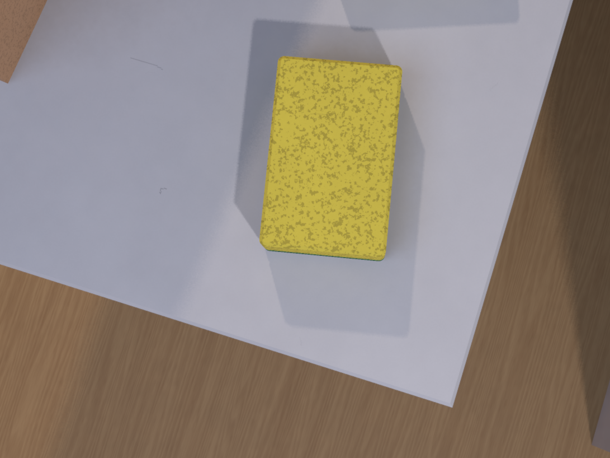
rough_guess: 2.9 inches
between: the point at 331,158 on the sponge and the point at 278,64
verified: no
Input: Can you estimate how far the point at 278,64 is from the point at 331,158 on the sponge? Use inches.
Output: Roughly 2.4 inches.
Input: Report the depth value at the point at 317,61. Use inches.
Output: Approximately 24 inches.
